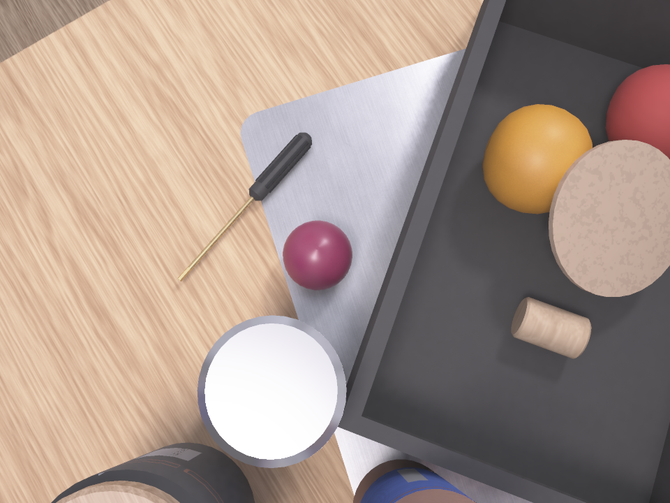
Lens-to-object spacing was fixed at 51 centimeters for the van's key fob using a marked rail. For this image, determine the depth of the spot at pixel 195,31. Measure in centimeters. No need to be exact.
45 centimeters

